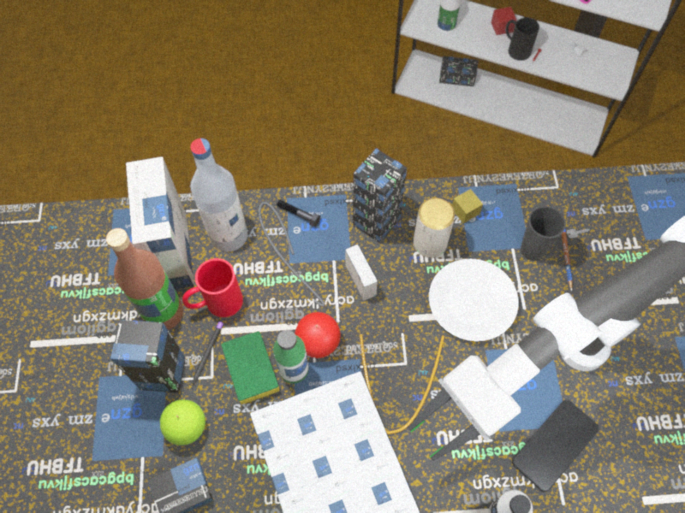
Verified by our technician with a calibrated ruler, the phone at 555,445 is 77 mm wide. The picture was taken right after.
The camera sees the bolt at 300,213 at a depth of 1411 mm.
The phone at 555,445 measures 77 mm across.
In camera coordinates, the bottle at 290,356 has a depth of 1162 mm.
